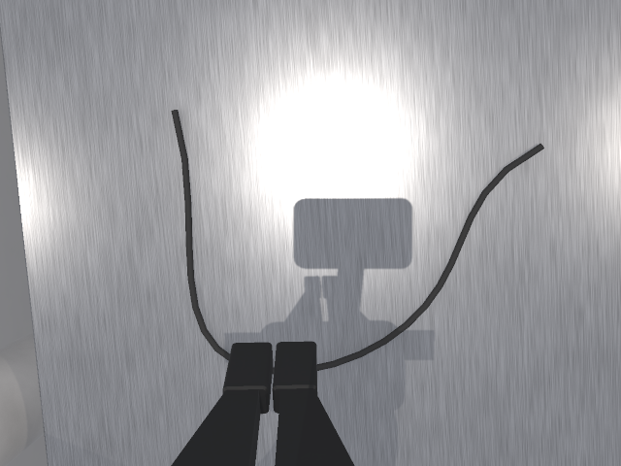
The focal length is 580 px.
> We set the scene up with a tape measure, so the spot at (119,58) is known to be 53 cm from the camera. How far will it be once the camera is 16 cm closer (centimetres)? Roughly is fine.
37 cm
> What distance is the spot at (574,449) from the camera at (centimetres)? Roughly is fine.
About 54 cm
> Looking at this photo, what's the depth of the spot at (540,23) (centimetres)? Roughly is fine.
About 51 cm
